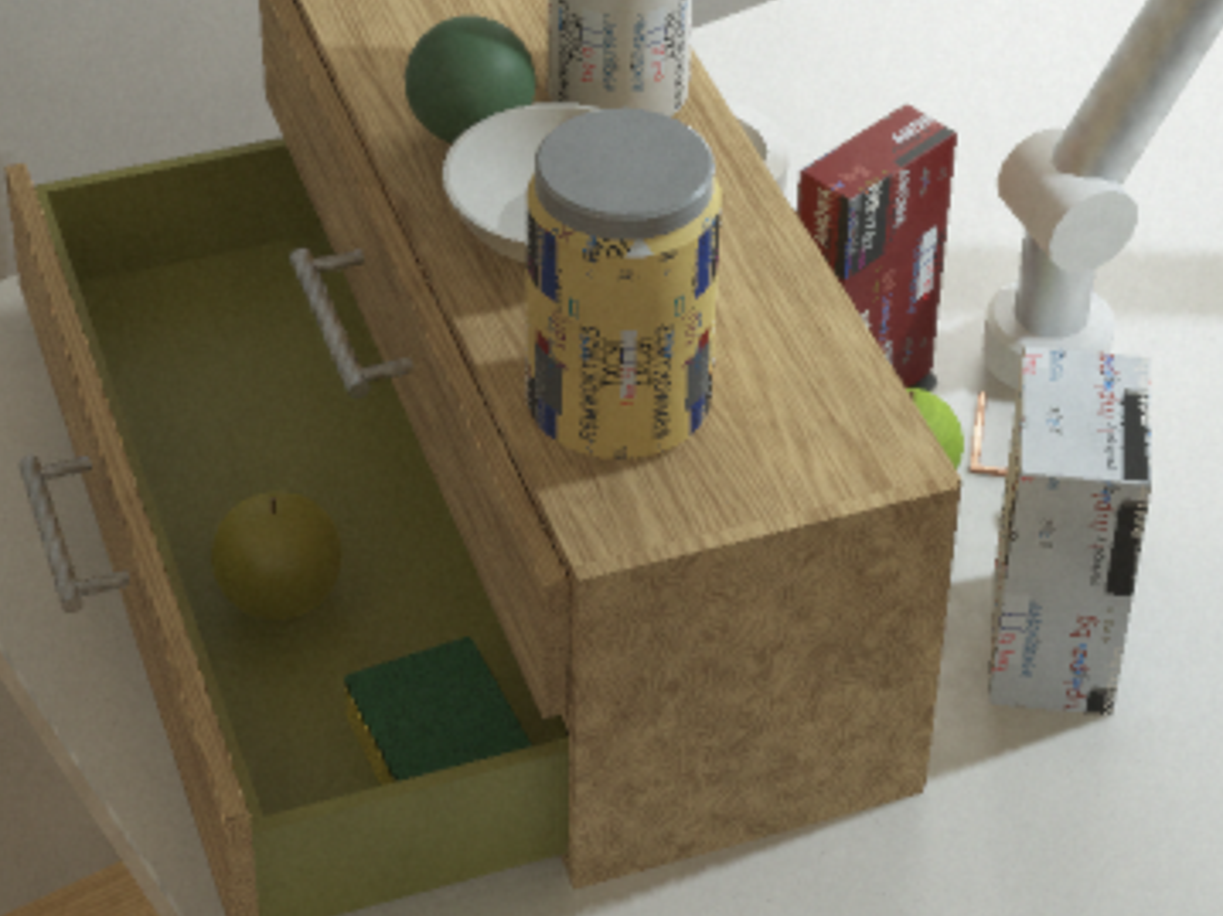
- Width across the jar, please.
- 0.3 ft
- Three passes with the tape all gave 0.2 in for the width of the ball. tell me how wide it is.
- I think there's been a mix-up: it looks like 0.2 ft, not 0.2 in.
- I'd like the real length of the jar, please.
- 0.5 ft
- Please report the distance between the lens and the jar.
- 4.6 ft
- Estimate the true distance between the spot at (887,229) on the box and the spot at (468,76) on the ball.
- 0.9 ft
